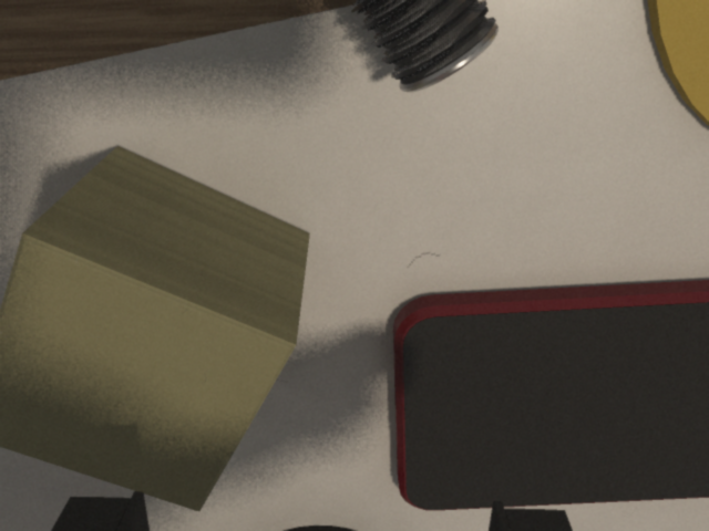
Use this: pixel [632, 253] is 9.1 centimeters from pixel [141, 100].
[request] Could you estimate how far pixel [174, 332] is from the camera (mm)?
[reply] That's 78 mm.
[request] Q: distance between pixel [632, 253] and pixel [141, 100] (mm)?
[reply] It's 91 mm, as stated.
